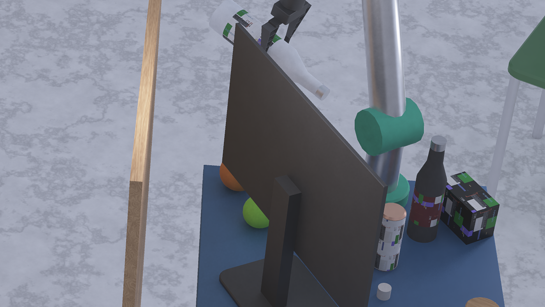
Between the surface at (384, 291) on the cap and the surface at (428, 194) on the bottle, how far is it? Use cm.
Around 22 cm.
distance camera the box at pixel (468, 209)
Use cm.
Around 349 cm.
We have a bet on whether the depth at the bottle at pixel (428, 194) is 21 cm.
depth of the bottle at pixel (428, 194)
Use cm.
Around 345 cm.
